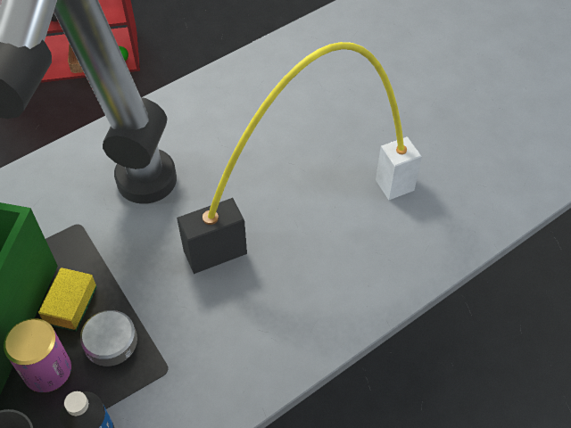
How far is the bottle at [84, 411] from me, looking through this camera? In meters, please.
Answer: 1.04
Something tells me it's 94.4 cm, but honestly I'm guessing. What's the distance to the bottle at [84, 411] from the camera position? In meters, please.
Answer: 1.04
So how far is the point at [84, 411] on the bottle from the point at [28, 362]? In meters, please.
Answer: 0.12
